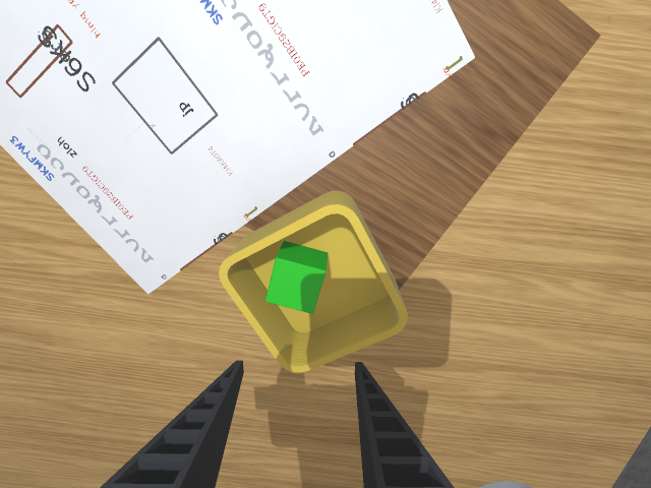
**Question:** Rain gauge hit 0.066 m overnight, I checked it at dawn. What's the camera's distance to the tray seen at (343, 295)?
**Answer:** 0.258 m.

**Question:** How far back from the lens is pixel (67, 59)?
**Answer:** 0.209 m.

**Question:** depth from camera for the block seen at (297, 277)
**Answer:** 0.215 m.

